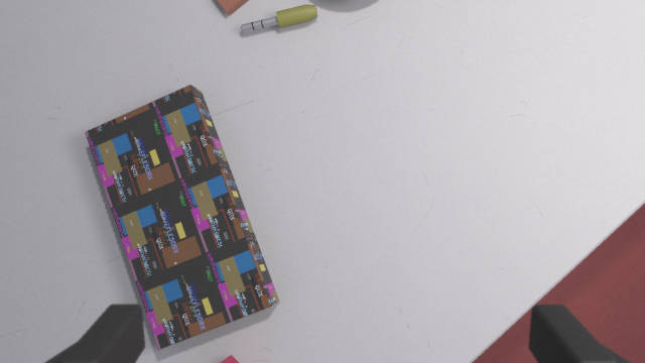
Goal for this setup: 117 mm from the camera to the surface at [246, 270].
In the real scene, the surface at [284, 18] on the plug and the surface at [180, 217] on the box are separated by 169 mm, point to point.
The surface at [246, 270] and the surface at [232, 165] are 85 mm apart.
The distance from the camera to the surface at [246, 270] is 393 mm.
